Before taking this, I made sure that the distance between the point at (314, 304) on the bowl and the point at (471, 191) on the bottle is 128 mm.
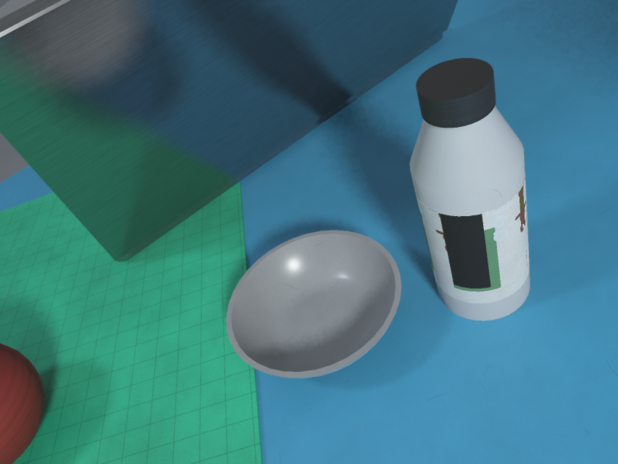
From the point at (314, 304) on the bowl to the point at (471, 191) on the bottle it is 128 mm.
